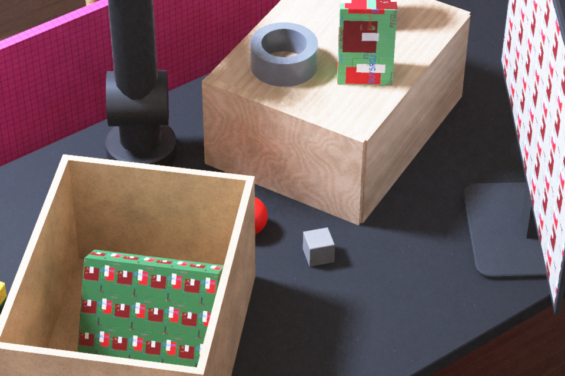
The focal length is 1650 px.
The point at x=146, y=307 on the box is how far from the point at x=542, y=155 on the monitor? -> About 0.64 m
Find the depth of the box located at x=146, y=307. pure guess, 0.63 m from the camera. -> About 2.46 m
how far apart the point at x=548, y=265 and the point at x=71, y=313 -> About 0.75 m
